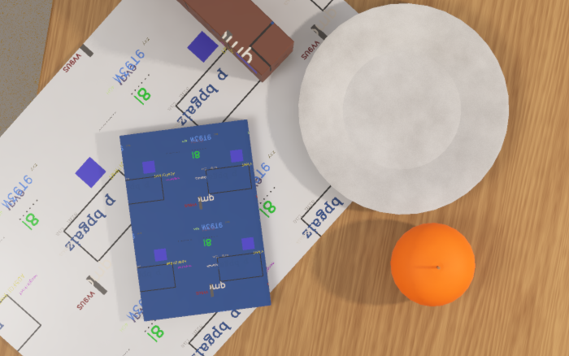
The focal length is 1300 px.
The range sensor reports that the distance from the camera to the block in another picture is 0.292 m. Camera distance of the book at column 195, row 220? 1.234 m
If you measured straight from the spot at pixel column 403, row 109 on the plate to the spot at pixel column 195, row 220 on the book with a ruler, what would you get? 0.225 m
